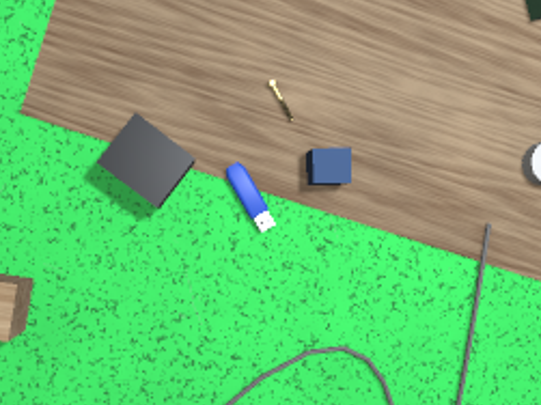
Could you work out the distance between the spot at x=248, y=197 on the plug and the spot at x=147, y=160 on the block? 7.8 cm.
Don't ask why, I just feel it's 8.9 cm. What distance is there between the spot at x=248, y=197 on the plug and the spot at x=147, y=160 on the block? 7.8 cm.
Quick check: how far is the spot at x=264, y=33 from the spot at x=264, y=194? 11.8 cm.
